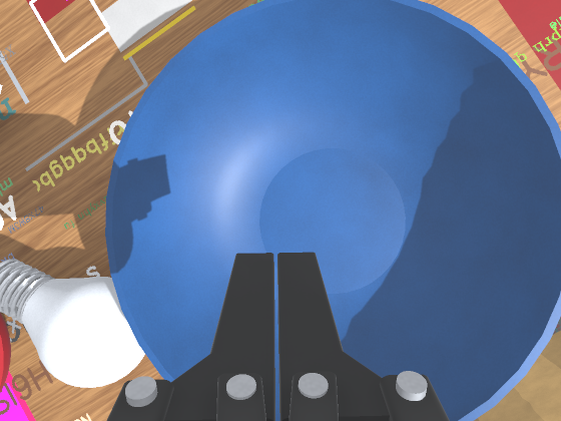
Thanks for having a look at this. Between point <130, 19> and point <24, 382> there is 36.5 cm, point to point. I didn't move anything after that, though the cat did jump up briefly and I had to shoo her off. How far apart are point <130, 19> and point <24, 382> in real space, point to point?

36.5 cm

